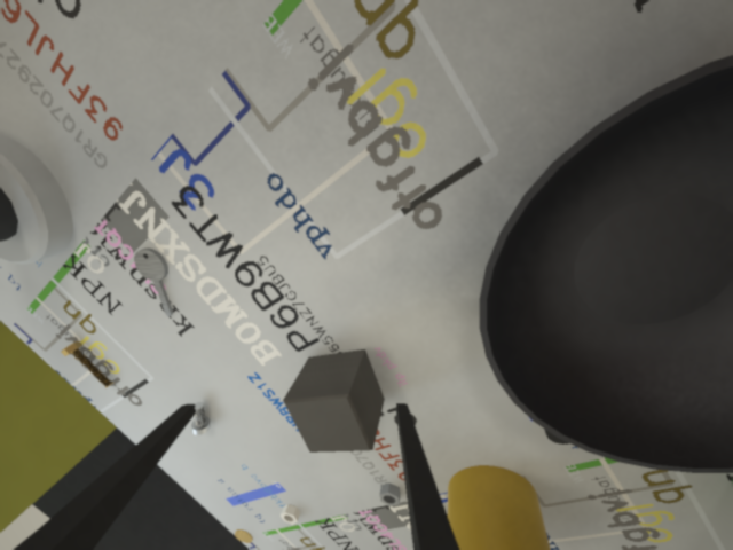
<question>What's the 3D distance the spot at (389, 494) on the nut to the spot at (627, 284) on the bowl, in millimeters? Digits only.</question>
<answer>237</answer>
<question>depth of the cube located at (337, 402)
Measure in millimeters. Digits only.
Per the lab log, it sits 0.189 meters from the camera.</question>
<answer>189</answer>
